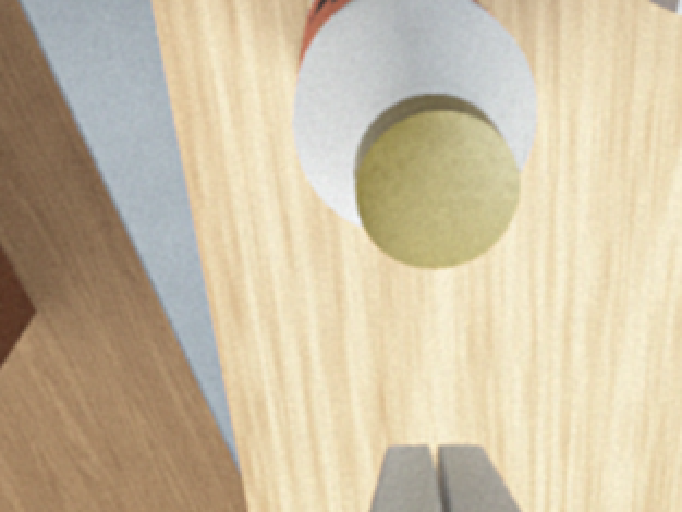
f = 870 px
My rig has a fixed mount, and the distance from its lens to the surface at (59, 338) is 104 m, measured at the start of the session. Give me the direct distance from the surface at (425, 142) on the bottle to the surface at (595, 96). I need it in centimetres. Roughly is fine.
Roughly 18 centimetres

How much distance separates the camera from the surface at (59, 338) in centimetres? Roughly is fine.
That 104 m doesn't fit this picture. I'd estimate 104 centimetres.

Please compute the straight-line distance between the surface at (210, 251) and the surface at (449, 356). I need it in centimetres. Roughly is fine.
Roughly 10 centimetres

